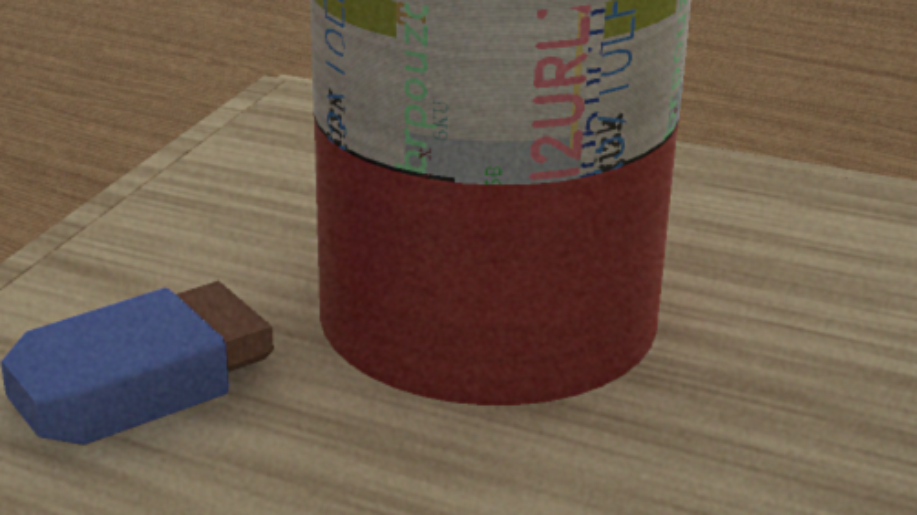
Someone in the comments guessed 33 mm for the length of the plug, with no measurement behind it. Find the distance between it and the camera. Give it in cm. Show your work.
Physical span ≈ 4.4 cm
Edge pixels: (12, 401), (264, 321)
Apparent span = √((264 - 12)² + (401 - 321)²) = 264 px
Focal length ≈ 1480 px
Depth = focal length · physical span / apparent span = 1480 · 4.4 / 264 = 24.7 cm
